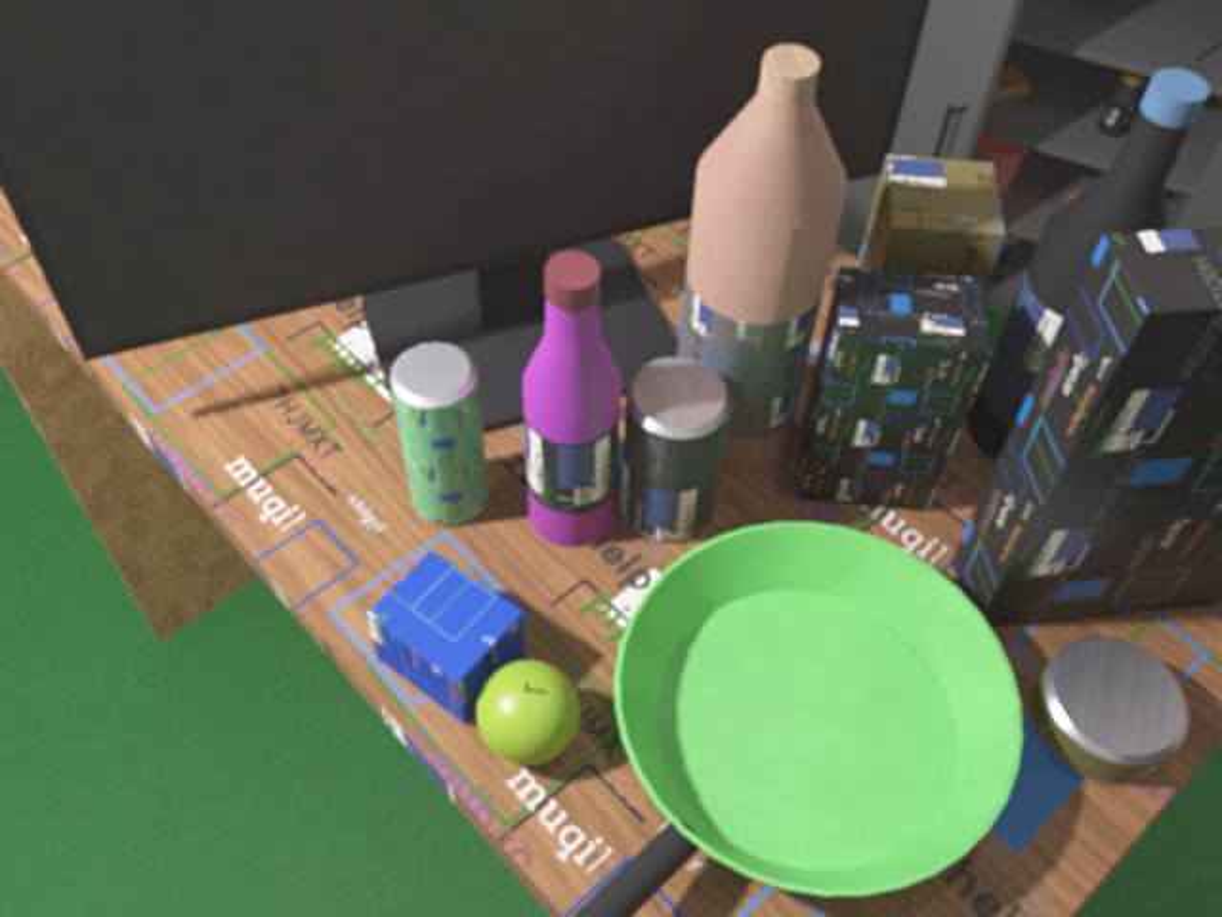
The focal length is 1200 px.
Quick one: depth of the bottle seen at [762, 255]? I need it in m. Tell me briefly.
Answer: The camera sees the bottle seen at [762, 255] at a depth of 0.694m.
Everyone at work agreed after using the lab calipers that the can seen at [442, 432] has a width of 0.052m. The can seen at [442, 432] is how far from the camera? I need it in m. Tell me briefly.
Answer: The camera sees the can seen at [442, 432] at a depth of 0.751m.
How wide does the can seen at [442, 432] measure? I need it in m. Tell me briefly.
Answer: The width of the can seen at [442, 432] is 0.052m.
